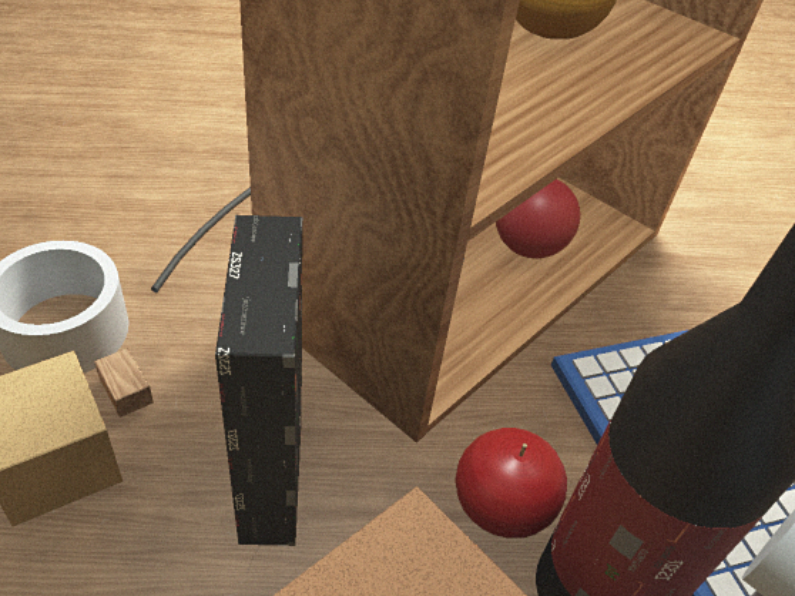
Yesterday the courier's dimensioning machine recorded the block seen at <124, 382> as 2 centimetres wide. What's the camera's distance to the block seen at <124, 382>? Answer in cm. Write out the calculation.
Physical size ≈ 2.0 cm, as given
Edge pixels: (106, 391), (141, 373)
Apparent size = √((141 − 106)² + (391 − 373)²) = 39 px
Focal length ≈ 780 px
Depth = focal length × physical size / apparent size = 780 × 2.0 / 39 = 40.0 cm
